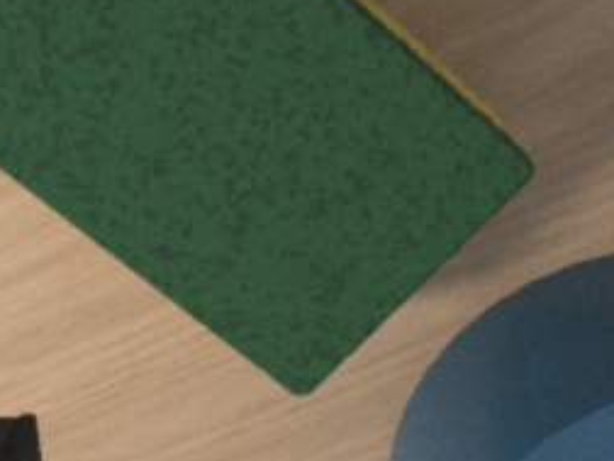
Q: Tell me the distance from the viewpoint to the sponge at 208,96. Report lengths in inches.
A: 6.5
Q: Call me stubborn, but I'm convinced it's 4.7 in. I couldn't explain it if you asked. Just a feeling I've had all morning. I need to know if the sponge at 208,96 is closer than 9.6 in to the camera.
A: Yes
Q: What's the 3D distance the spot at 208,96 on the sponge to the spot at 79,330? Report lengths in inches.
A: 2.9
